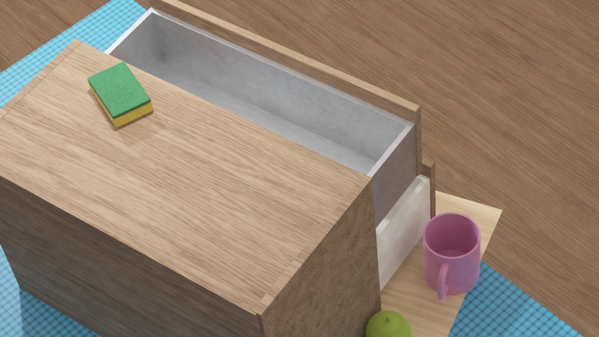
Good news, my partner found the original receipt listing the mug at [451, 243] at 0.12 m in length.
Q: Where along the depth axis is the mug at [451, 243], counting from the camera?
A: 1.88 m.
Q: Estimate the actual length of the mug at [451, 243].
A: That's given as 0.12 m.
